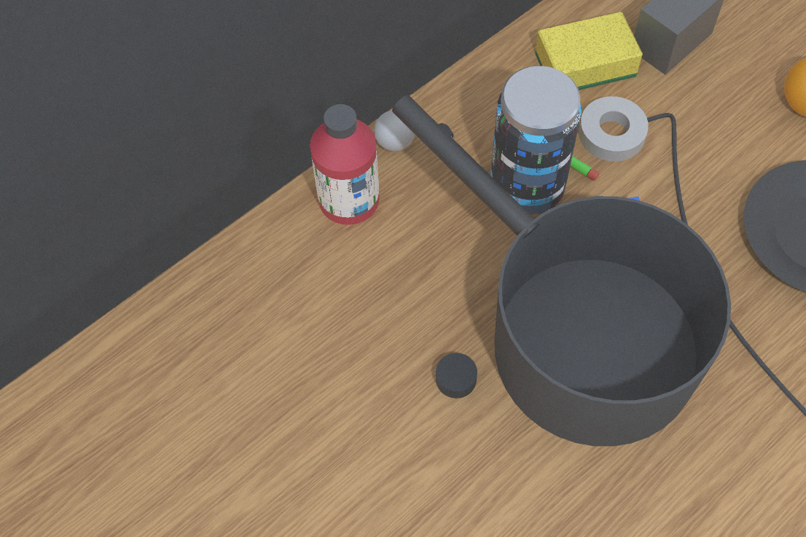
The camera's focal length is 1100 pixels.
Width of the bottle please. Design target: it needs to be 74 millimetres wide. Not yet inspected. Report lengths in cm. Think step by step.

Depth: about 104.6 cm
Edge pixels: (314, 167), (377, 160)
Size in the image = sqrt((377 - 314)^2 + (167 - 160)^2) = 63 px
True size = depth * size in the image / focal length = 104.6 * 63 / 1100 = 6.0 cm
